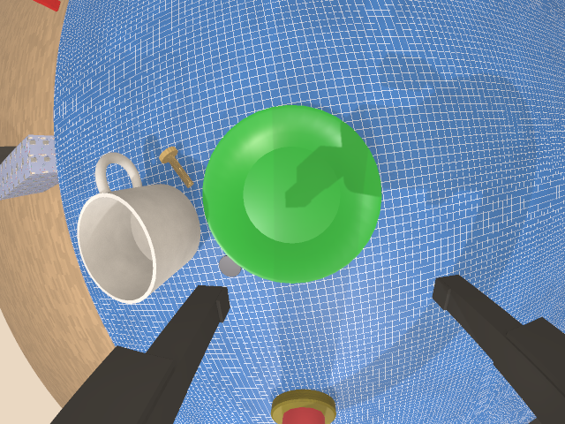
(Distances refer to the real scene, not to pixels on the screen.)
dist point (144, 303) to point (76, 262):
155 cm
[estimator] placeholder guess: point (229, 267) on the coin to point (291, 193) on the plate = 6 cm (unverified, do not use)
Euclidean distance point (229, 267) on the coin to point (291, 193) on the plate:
10 cm
